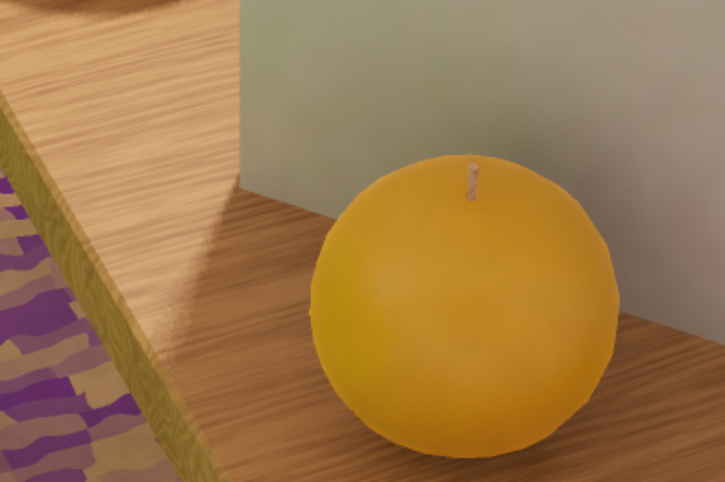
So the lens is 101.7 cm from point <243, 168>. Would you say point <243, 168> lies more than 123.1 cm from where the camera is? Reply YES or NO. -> NO
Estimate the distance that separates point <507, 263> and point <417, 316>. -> It comes to 3 cm.
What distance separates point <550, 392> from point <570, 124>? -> 9.8 cm
